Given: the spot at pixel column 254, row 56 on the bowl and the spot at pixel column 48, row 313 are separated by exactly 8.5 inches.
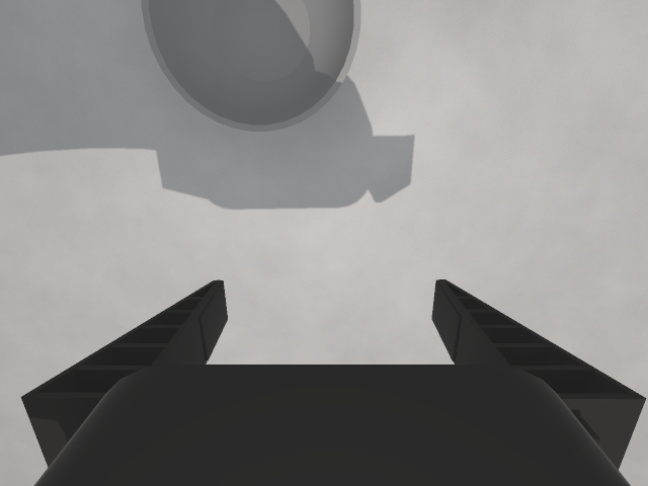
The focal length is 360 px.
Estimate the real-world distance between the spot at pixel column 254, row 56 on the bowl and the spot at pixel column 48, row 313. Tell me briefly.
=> 8.5 inches
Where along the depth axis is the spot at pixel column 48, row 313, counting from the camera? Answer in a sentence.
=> That's 9.6 inches.
